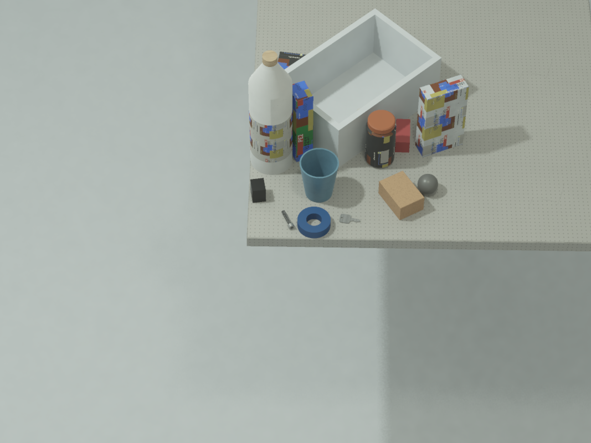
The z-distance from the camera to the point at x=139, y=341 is 4.37 m.
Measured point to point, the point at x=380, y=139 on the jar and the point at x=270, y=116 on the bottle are 0.24 m apart.
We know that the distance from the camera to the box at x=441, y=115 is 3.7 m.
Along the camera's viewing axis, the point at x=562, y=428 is 4.24 m out.
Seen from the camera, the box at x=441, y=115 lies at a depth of 3.7 m.
